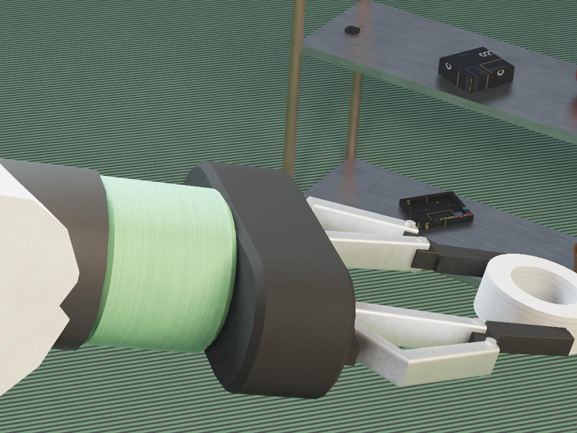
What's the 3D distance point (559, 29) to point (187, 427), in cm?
147.7
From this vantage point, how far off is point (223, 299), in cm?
69.7
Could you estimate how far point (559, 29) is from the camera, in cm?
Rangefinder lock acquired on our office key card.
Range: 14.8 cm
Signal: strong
353.9
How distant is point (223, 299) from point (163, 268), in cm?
2.8
